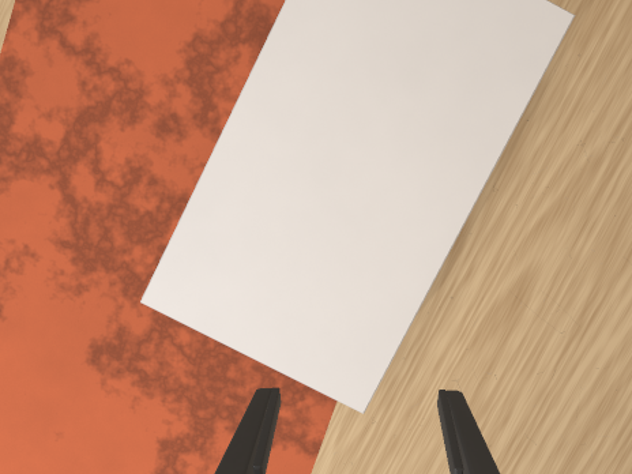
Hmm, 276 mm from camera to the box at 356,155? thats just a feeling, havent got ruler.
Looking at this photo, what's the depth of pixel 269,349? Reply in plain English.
Close to 216 mm.
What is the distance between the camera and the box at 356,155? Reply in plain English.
It's about 208 mm away.
